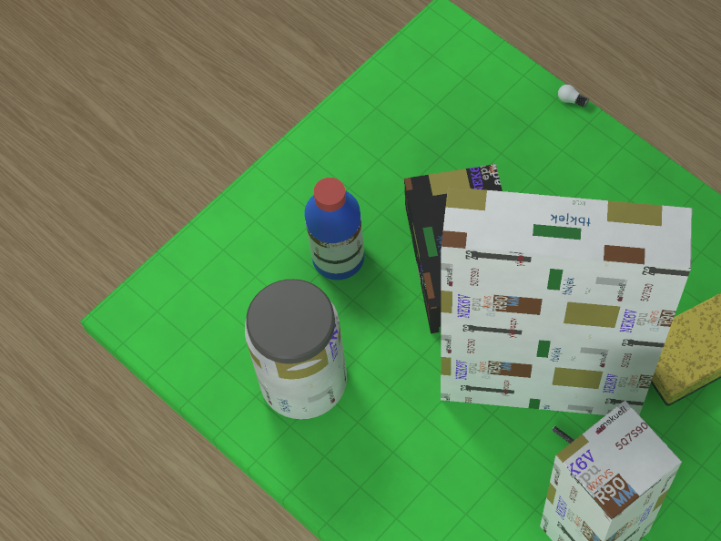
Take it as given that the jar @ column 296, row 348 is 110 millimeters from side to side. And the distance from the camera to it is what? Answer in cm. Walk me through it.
Real span ≈ 11.0 cm (your figure)
Edge pixels: (252, 360), (340, 338)
Span in the image = sqrt((340 - 252)^2 + (360 - 338)^2) = 91 px
Focal length ≈ 1420 px
Distance from the camera = focal length * real span / span in the image = 1420 * 11.0 / 91 = 171.6 cm
